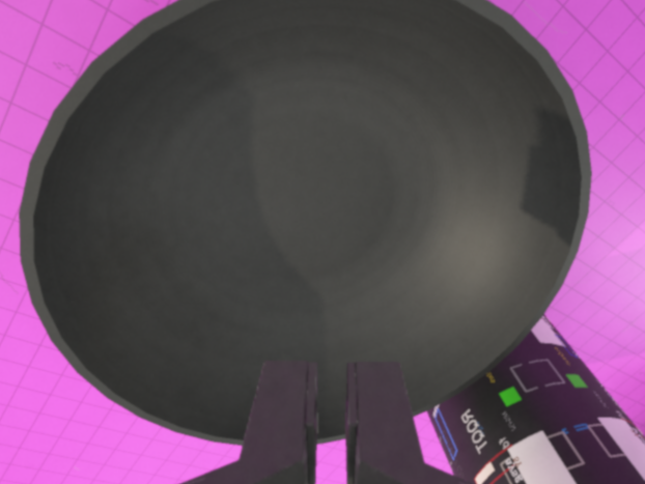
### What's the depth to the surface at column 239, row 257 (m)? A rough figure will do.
Around 0.18 m.

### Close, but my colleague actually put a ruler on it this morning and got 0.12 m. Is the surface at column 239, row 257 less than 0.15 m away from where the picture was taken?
Yep.

